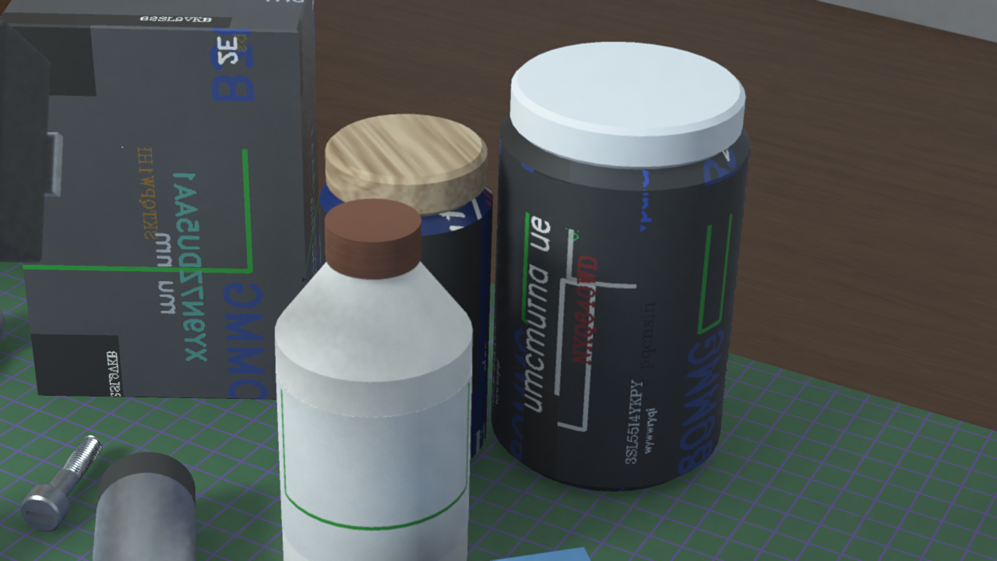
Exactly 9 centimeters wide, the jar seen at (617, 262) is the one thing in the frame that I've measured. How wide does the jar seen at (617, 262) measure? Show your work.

True size = 9.0 cm (your figure)
Answer: 9.0 cm
